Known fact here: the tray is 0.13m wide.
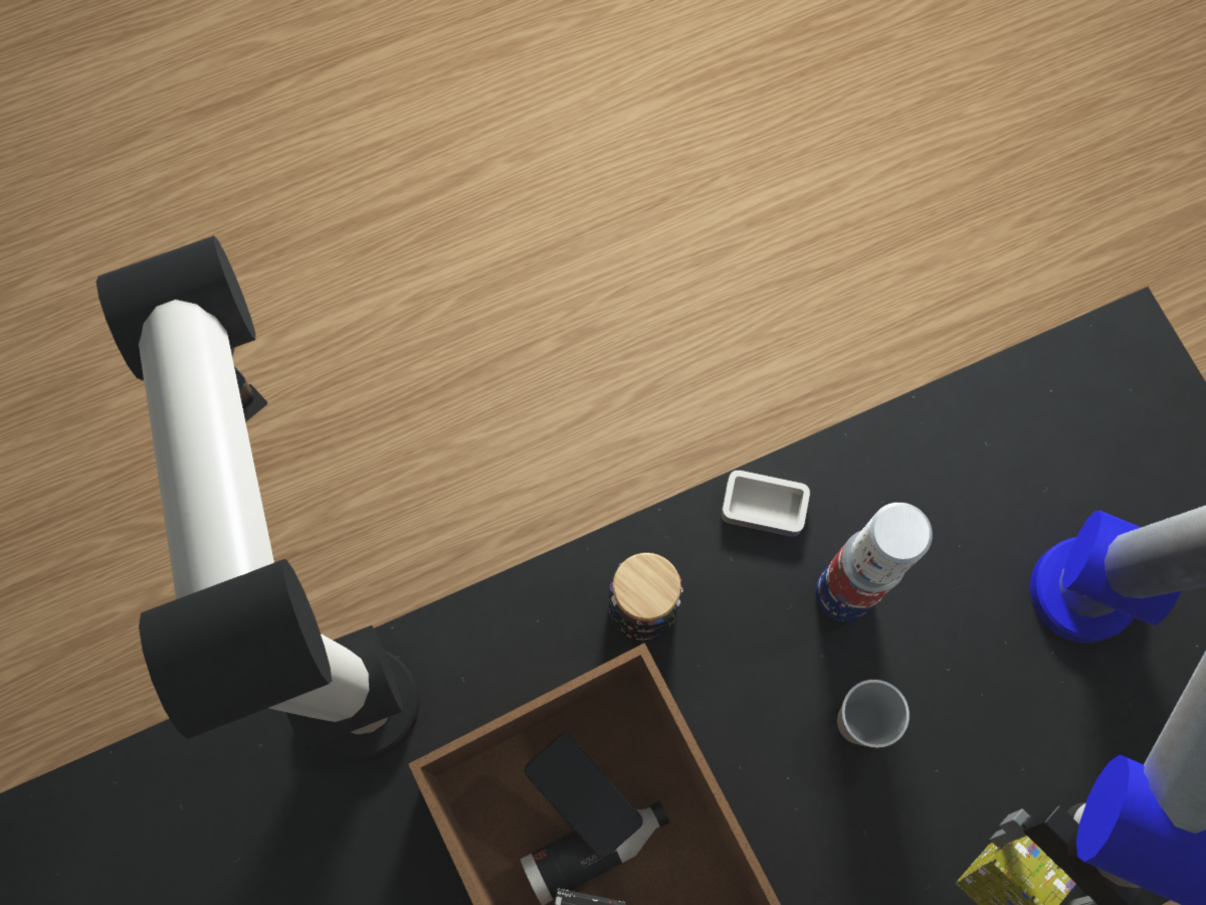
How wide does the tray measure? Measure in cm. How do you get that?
Physical size ≈ 13.0 cm (given)
Answer: 13.0 cm
